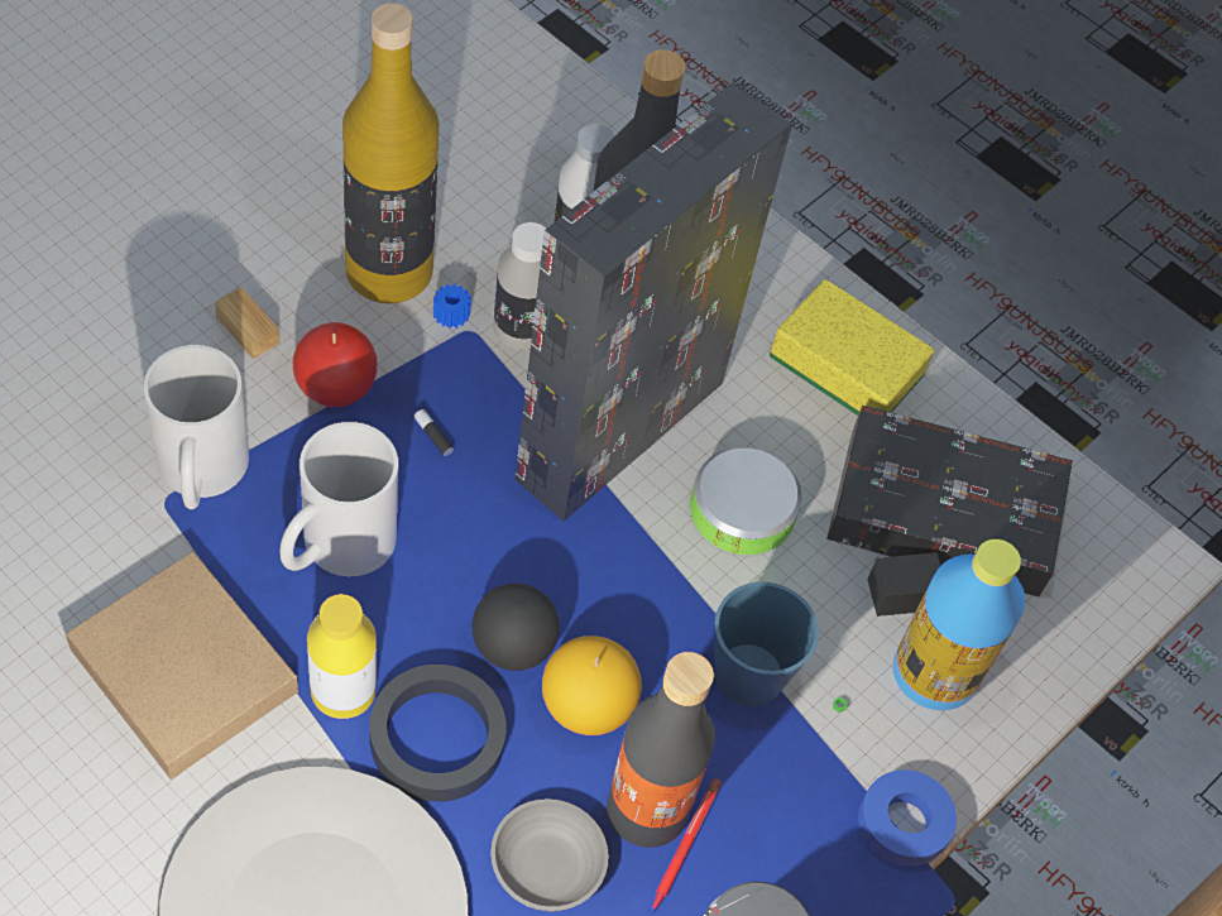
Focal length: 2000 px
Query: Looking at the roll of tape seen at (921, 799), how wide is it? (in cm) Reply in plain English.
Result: Looks like 7 cm.
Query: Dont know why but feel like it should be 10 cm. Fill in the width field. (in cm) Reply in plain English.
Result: It's about 7 cm across.
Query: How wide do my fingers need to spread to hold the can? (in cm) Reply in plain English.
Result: Just about 8 cm.
